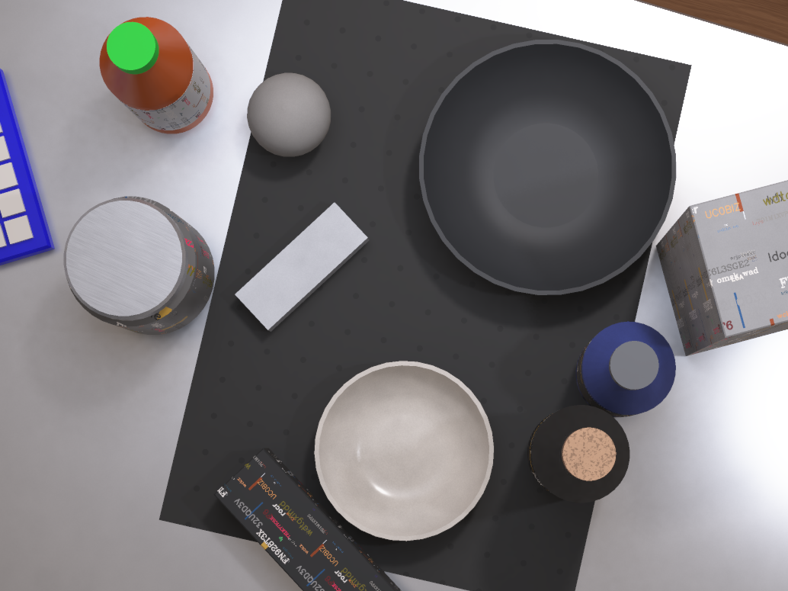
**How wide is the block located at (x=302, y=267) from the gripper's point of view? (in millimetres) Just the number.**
35

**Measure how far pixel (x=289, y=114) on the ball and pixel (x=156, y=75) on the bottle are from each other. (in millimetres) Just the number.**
105

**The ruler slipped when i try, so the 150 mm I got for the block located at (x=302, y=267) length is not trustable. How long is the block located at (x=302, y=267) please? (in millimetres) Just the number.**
92

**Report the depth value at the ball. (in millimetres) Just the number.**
1251

